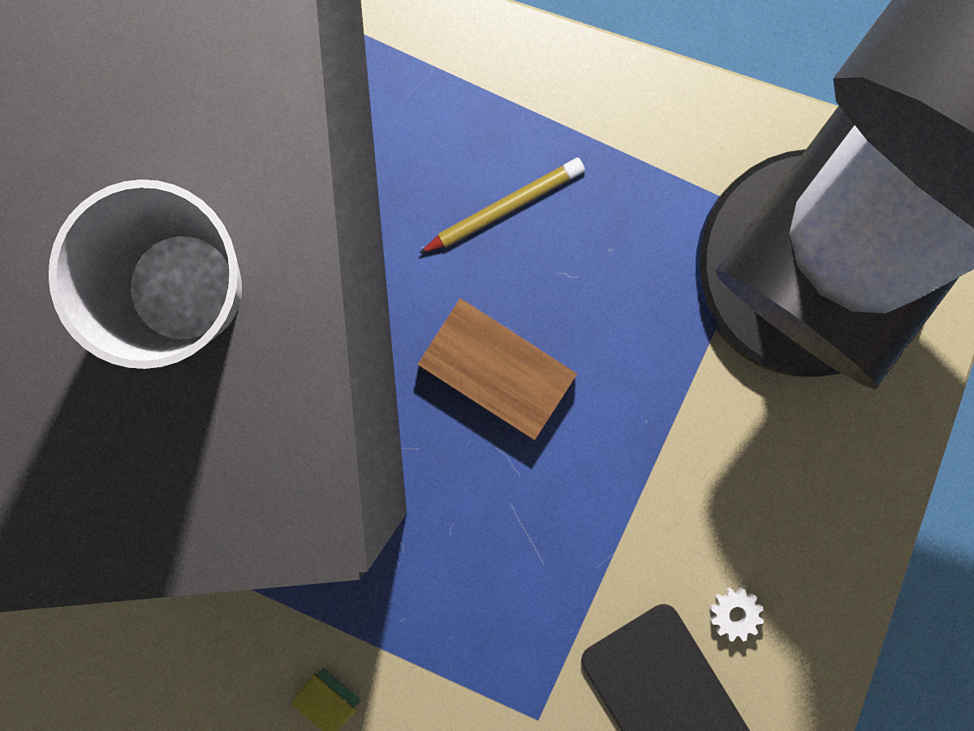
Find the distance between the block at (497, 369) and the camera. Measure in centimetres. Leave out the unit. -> 136.1
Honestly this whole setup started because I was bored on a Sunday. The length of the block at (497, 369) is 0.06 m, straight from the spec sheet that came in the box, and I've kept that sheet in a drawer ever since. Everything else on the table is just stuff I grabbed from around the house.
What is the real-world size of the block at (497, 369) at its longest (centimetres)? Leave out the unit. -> 6
